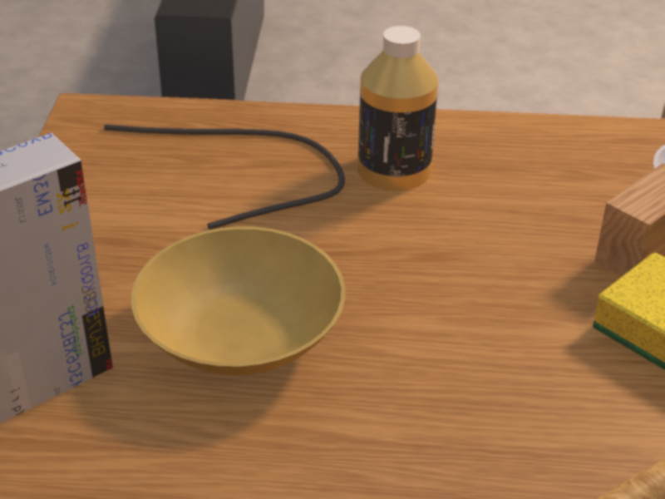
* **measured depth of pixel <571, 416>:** 0.759 metres
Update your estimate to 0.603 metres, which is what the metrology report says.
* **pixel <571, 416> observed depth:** 0.603 metres
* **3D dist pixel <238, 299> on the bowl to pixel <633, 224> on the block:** 0.242 metres
